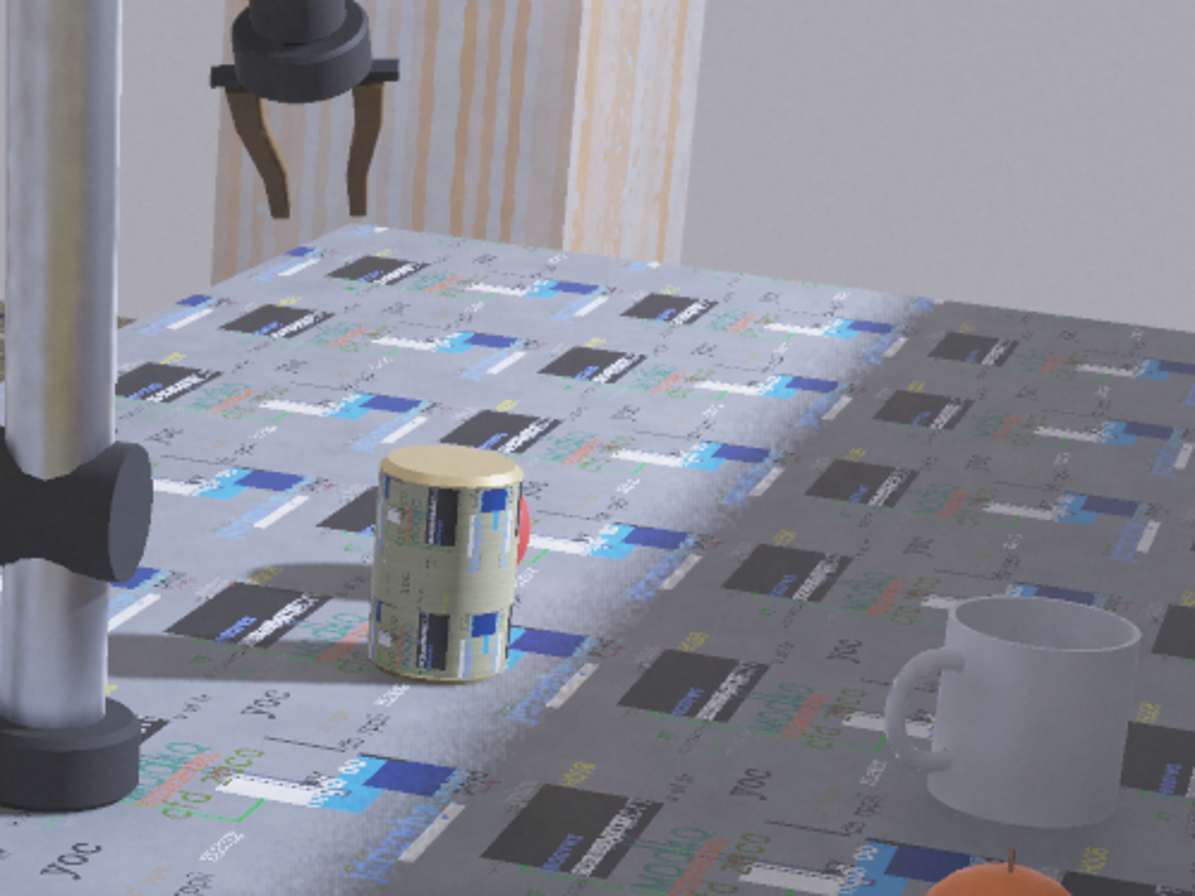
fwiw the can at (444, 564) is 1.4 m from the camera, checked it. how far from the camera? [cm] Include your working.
Distance from the camera = 140.0 cm (given)
So the depth is 140.0 cm.
